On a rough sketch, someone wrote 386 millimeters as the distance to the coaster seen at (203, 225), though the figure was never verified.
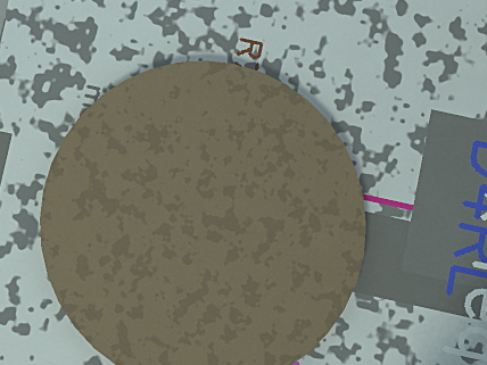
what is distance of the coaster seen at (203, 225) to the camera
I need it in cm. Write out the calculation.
Physical span: about 8.7 cm
Edges: (86, 110), (318, 341)
Span in pixels = sqrt((318 - 86)^2 + (341 - 110)^2) = 327 px
Focal length: about 1400 px
Depth = focal length * physical span / span in pixels = 1400 * 8.7 / 327 = 37.2 cm
